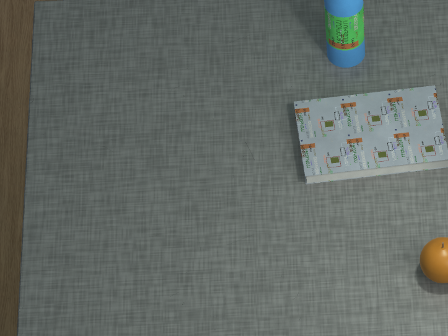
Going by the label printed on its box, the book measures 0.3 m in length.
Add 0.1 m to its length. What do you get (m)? 0.4 m.
